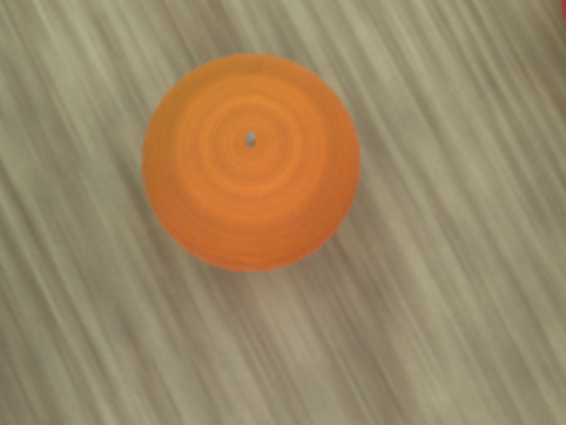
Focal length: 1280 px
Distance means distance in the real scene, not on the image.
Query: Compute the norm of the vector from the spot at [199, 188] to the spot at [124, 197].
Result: 6.3 cm
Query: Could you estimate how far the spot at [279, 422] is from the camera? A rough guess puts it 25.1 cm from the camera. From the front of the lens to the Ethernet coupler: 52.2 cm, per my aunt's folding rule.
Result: 40.8 cm
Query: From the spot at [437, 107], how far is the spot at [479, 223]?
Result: 4.1 cm
